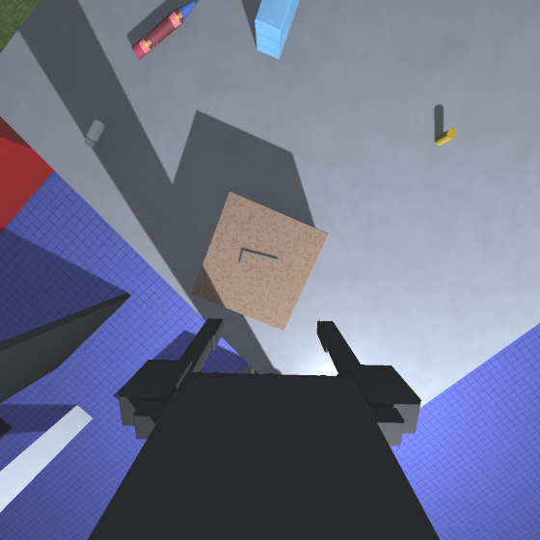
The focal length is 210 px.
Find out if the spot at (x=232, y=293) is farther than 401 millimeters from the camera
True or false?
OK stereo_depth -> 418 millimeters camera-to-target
true

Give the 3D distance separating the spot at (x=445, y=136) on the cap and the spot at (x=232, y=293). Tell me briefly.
It comes to 542 millimeters.

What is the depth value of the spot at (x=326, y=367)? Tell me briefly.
The camera is 555 millimeters from the spot at (x=326, y=367).

